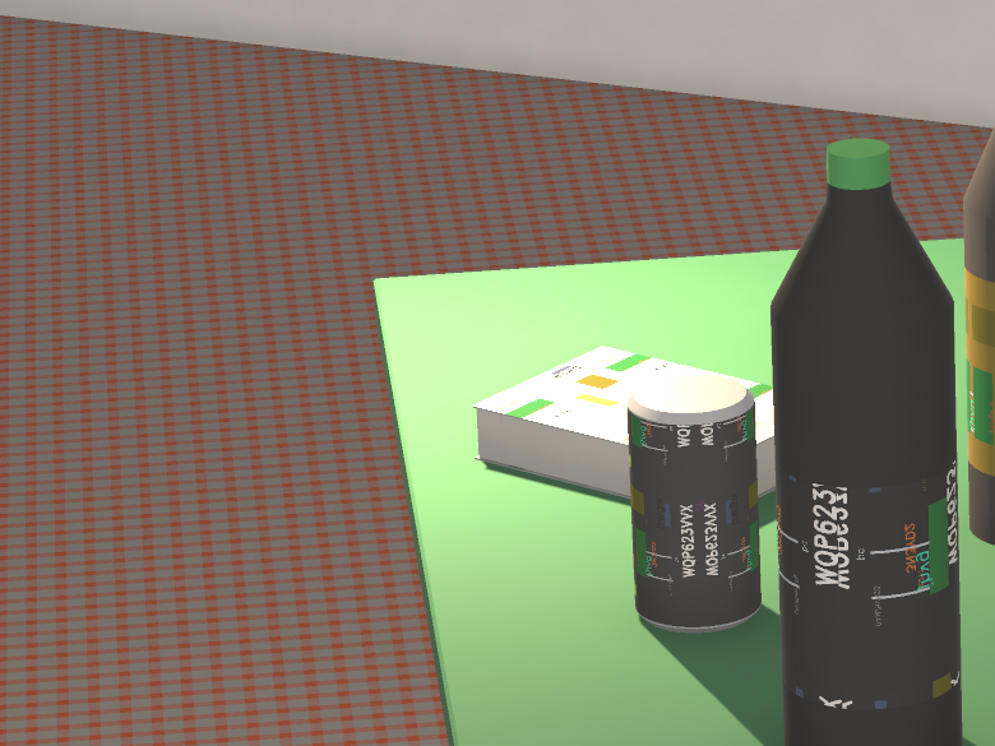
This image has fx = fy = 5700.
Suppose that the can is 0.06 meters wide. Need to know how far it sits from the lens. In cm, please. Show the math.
Real size = 6.0 cm (as stated)
Edge pixels: (632, 505), (757, 500)
Apparent size = √((757 − 632)² + (505 − 500)²) = 125 px
Depth = focal length × real size ÷ apparent size = 5700 × 6.0 ÷ 125 = 273.6 cm
